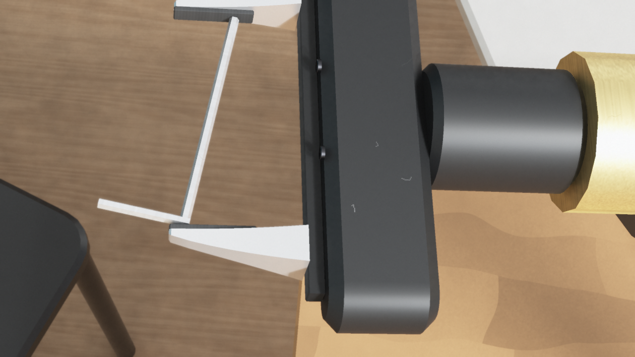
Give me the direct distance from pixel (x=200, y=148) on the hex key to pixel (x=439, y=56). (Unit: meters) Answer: Around 1.46 m, point to point.
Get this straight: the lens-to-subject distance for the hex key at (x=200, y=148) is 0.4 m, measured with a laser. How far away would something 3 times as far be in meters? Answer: That would be 1.2 m.
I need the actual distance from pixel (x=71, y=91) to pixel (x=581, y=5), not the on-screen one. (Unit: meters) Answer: I get 0.8 m.
